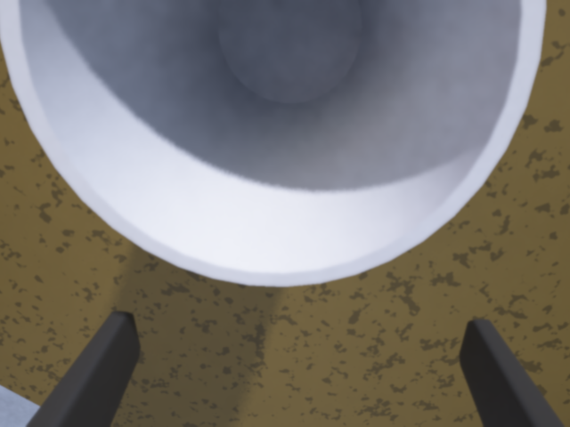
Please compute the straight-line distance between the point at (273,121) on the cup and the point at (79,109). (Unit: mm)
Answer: 69 millimeters
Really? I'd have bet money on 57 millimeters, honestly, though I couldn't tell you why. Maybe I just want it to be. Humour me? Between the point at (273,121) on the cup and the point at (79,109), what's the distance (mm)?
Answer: 69 millimeters
